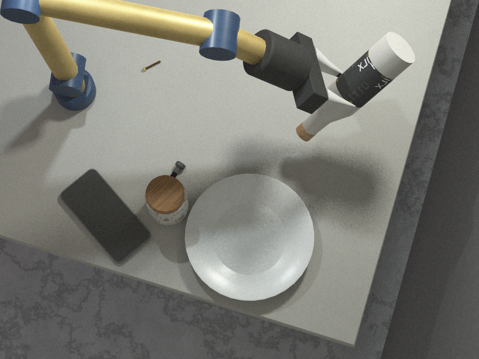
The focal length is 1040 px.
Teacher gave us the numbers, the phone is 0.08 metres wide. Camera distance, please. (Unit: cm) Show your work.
True span = 8.0 cm (your figure)
Endpoints: (88, 230), (123, 200)
Span in the image = sqrt((123 - 88)^2 + (230 - 200)^2) = 46 px
Depth = focal length * true span / span in the image = 1040 * 8.0 / 46 = 180.9 cm
